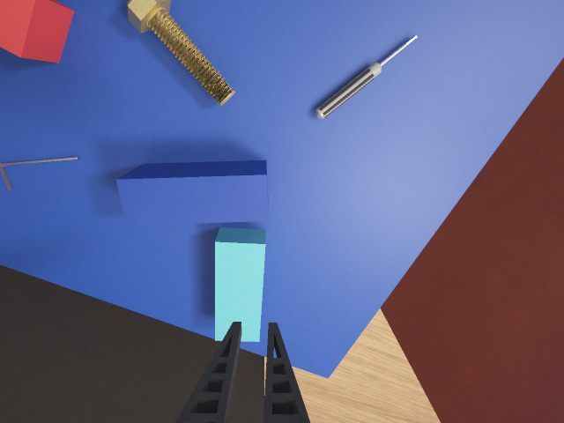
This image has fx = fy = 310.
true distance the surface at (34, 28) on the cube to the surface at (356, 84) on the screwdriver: 254 millimeters
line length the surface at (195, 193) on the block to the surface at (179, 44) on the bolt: 120 millimeters
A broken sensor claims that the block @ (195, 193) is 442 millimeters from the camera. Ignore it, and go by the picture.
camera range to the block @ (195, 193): 256 millimeters
